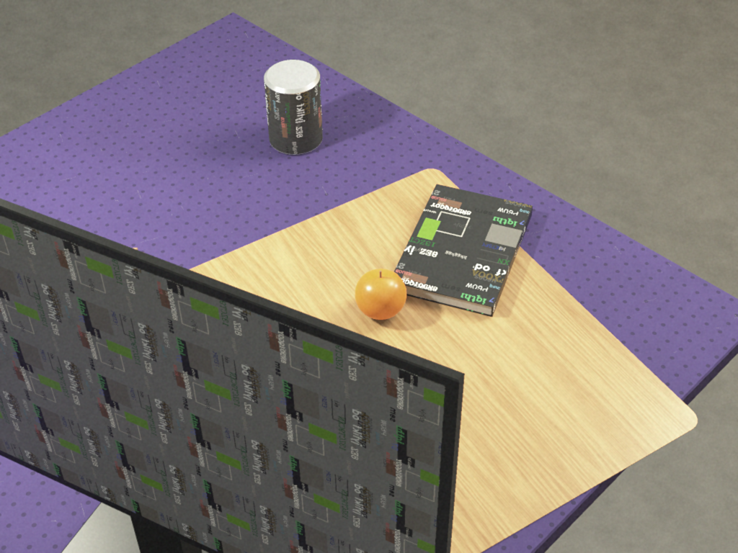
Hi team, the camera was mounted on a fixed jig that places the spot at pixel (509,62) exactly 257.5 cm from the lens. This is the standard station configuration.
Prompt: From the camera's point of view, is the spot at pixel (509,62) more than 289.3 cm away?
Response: no

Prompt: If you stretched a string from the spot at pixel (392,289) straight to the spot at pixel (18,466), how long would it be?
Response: 35.3 cm

